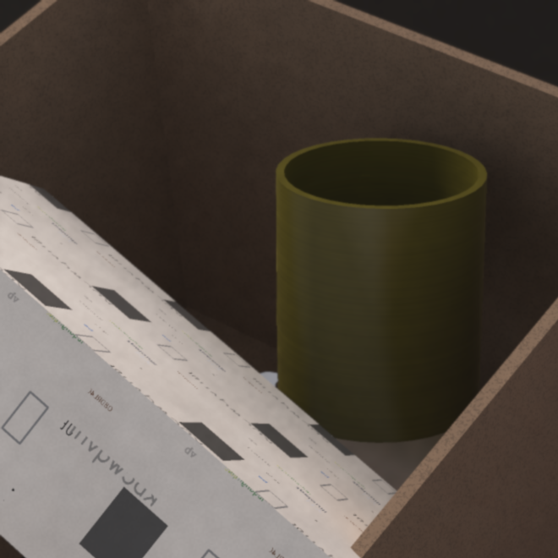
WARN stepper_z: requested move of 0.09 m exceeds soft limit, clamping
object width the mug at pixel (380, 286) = 0.077 m
